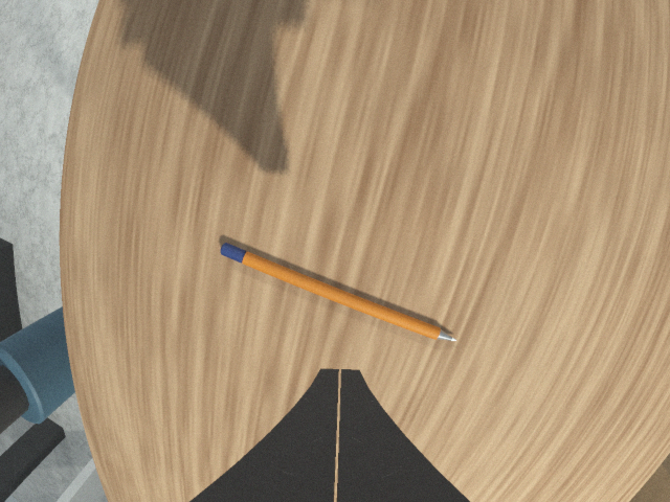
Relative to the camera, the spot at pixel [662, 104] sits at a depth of 13.5 centimetres.
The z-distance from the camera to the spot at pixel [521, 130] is 15.2 centimetres.
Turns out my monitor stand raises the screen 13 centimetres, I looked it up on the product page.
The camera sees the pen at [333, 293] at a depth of 17.5 centimetres.
